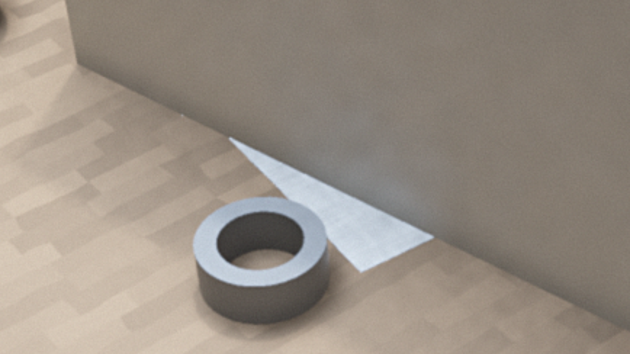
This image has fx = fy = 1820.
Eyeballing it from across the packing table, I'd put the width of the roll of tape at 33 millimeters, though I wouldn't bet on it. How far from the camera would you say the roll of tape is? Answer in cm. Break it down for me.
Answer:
True size ≈ 4.6 cm
Edge pixels: (198, 269), (327, 251)
Apparent size = √((327 − 198)² + (269 − 251)²) = 130 px
Depth = focal length × true size ÷ apparent size = 1820 × 4.6 ÷ 130 = 64.4 cm
